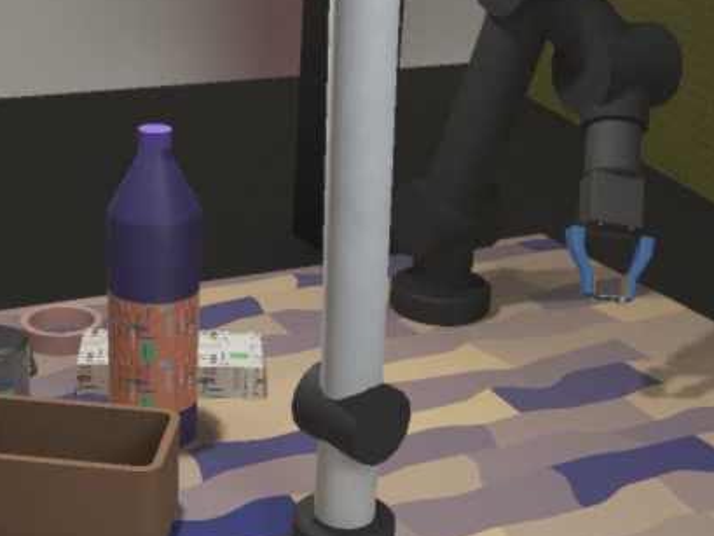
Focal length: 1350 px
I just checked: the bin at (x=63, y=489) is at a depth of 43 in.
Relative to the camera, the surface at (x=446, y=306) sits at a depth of 64 in.
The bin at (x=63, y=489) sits 43 in from the camera.
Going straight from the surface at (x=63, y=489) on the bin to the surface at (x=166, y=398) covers 8 in.
